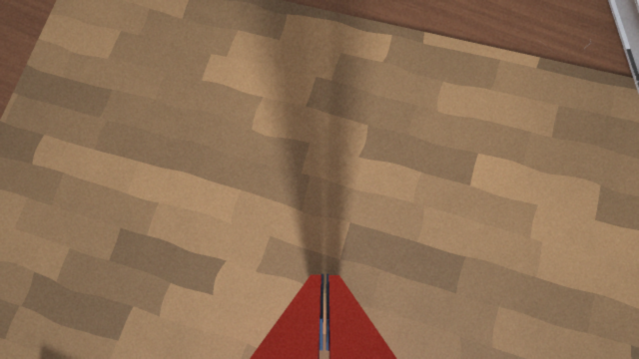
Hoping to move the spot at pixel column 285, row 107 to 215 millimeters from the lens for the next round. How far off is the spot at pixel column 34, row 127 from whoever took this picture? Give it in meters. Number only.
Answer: 0.173
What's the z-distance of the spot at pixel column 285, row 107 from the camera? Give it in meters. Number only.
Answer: 0.166
